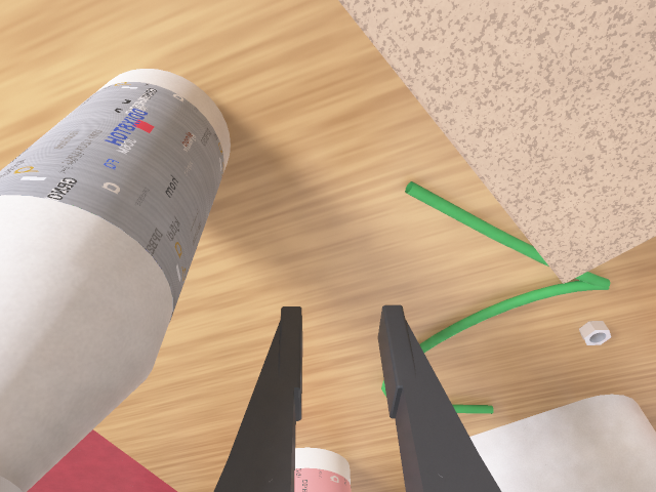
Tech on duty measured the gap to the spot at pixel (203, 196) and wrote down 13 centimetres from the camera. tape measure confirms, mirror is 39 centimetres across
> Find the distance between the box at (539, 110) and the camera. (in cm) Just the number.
9.3
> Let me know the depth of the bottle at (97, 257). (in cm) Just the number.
8.2
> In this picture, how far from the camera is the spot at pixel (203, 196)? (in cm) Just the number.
13
